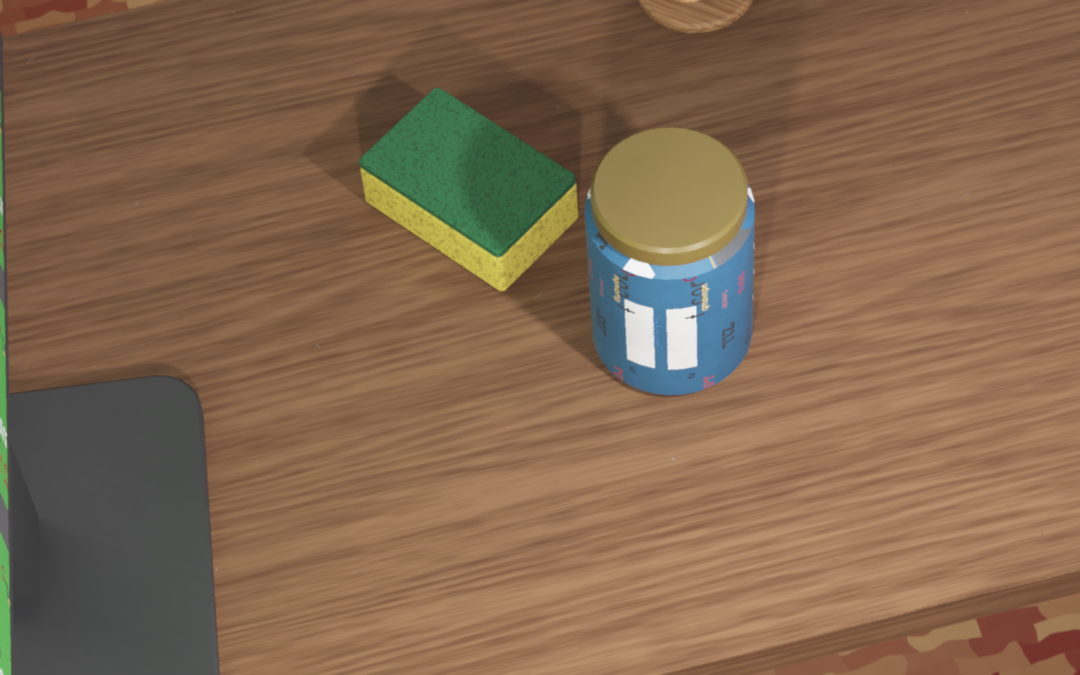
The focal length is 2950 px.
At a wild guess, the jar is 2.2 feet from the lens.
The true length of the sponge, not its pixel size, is 0.4 feet.
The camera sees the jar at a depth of 4.9 feet.
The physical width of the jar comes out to 0.3 feet.
